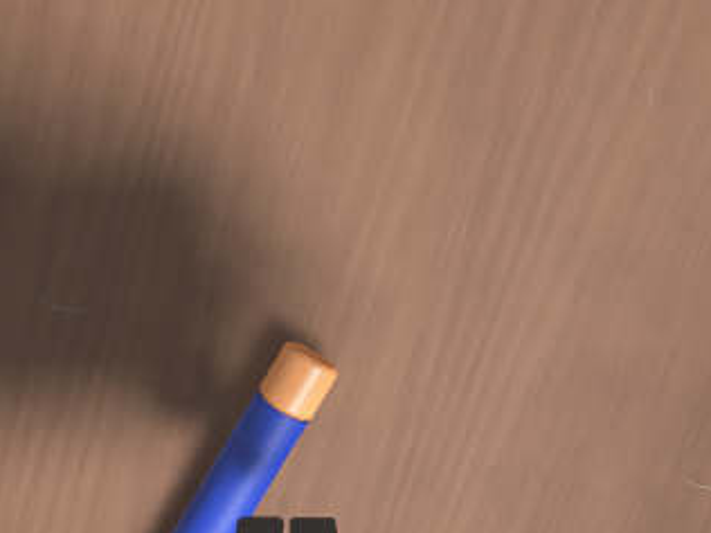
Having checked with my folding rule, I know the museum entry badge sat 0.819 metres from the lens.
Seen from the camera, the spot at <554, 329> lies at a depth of 0.188 metres.
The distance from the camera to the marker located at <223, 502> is 0.166 metres.
